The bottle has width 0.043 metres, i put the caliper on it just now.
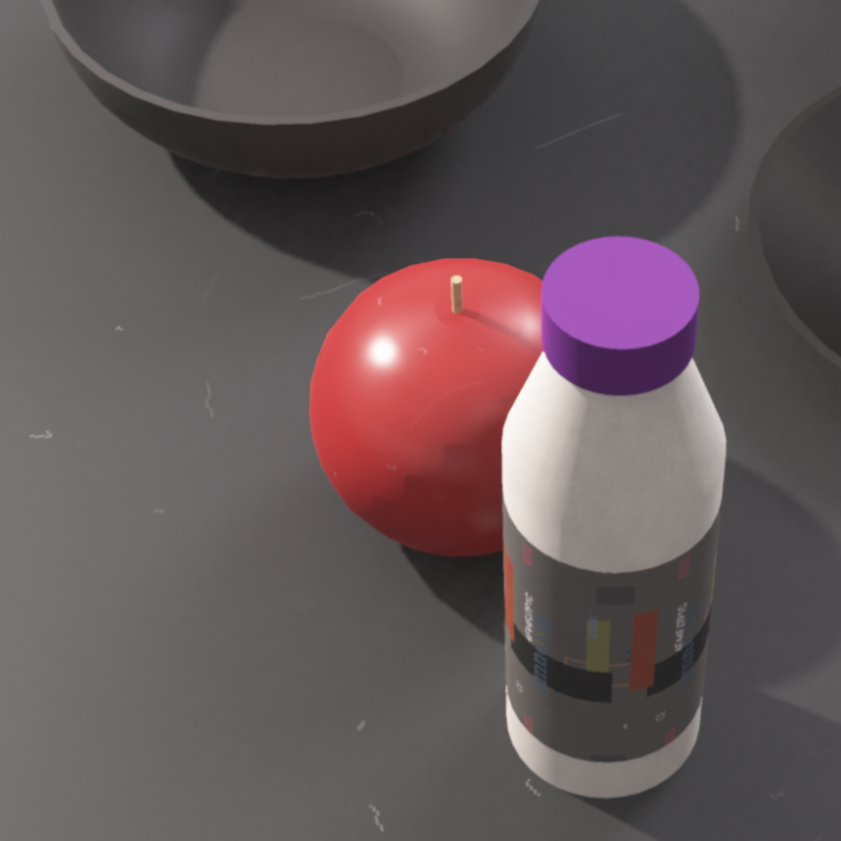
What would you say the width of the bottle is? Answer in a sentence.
No need to estimate: it's 0.043 metres.
